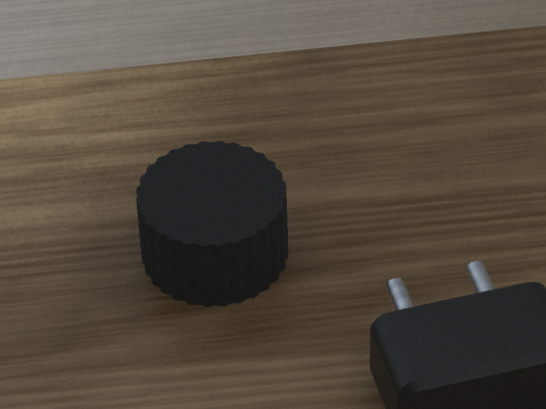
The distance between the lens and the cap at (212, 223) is 51.4 cm.
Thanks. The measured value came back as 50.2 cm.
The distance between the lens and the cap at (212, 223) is 50.2 cm.
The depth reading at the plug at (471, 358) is 47 cm.
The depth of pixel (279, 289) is 51.4 cm.
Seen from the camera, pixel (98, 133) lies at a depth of 55.3 cm.
